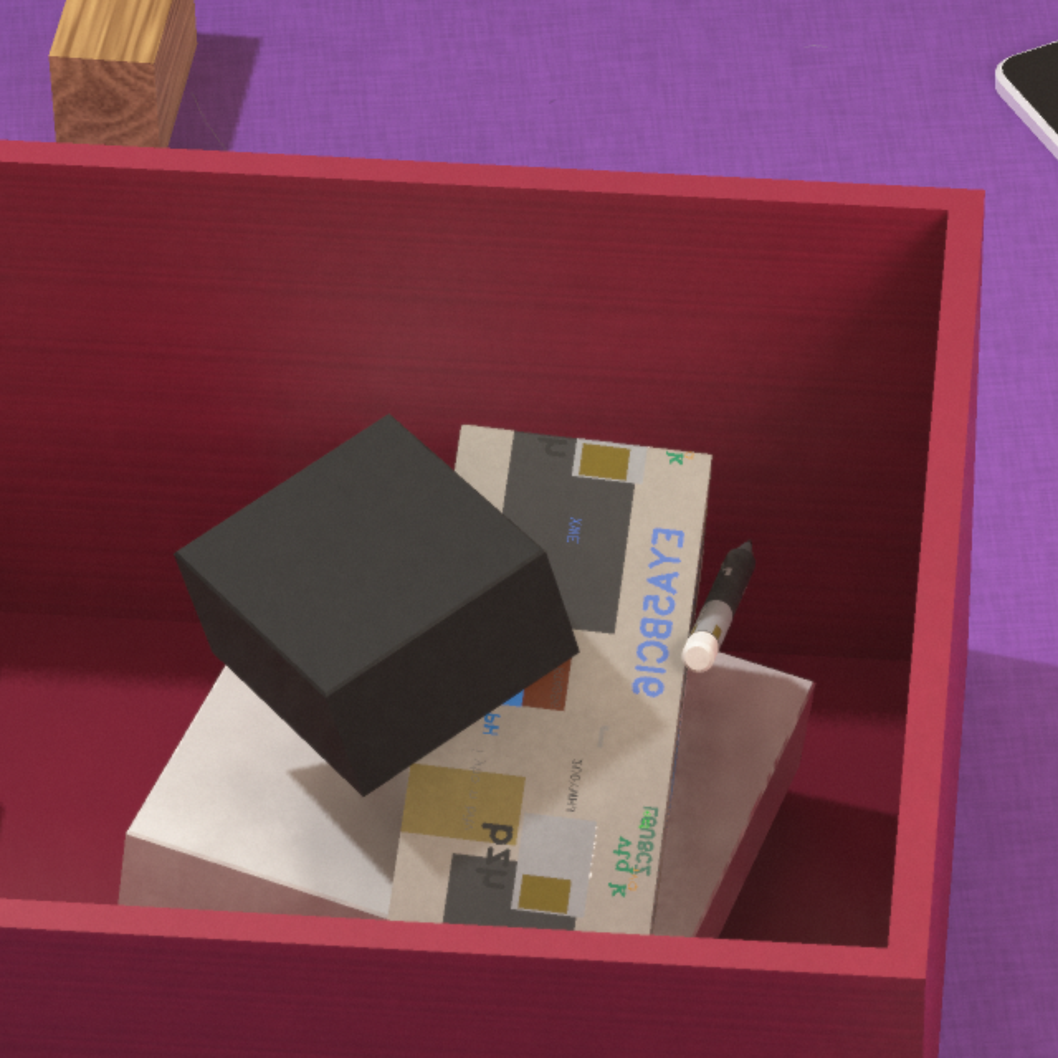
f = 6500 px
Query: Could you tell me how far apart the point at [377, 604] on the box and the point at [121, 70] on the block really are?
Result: Approximately 1.3 feet
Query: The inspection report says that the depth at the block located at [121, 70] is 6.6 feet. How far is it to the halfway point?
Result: 3.3 feet
